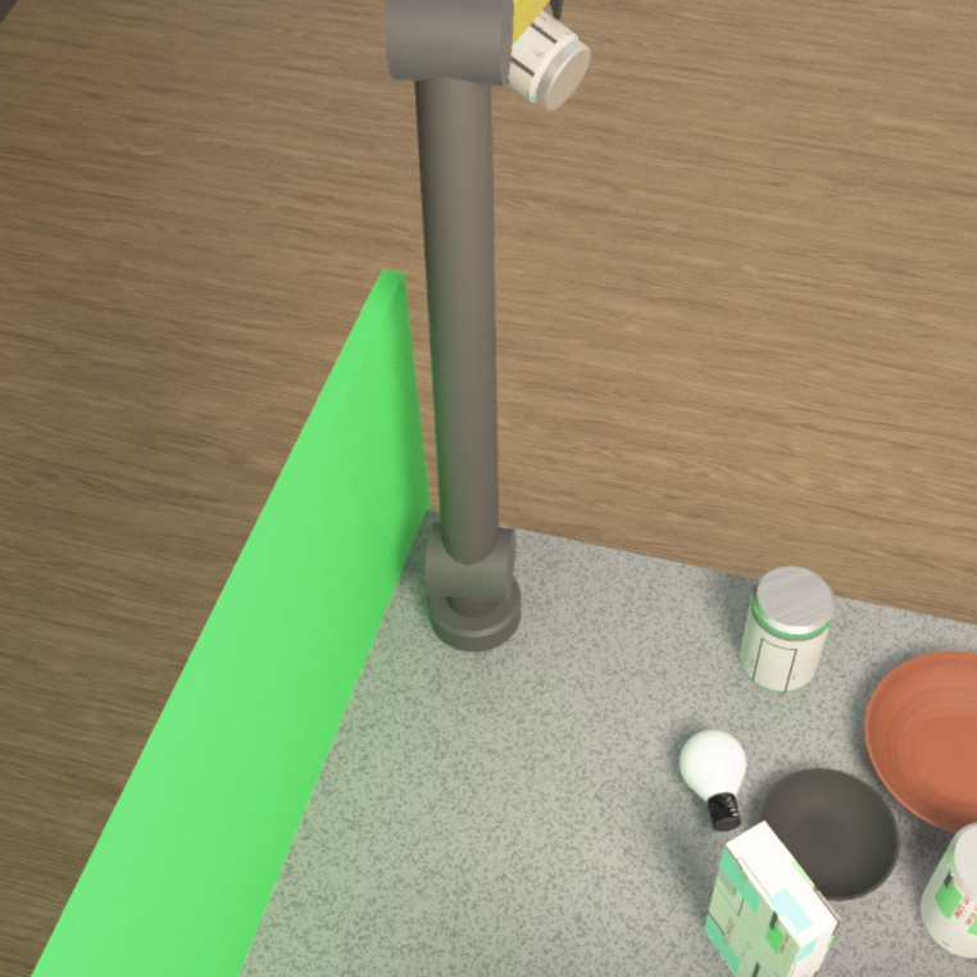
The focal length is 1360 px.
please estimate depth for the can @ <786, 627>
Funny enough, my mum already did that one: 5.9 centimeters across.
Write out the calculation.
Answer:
Actual span = 5.9 cm (as stated)
Edges: (747, 619), (825, 638)
Apparent span = √((825 − 747)² + (638 − 619)²) = 80 px
Distance = focal length × actual span ÷ apparent span = 1360 × 5.9 ÷ 80 = 100.3 cm
